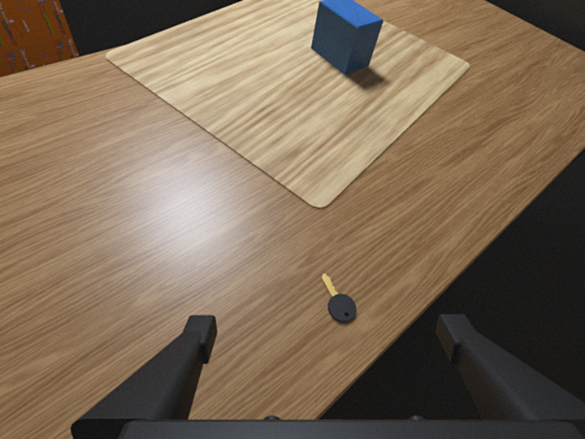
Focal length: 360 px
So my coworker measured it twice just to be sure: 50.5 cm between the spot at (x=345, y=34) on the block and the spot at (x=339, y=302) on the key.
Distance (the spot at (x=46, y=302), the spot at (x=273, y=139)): 37.5 cm
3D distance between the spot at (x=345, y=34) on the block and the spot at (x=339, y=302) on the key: 50.5 cm
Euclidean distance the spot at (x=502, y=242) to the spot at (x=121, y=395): 209 cm
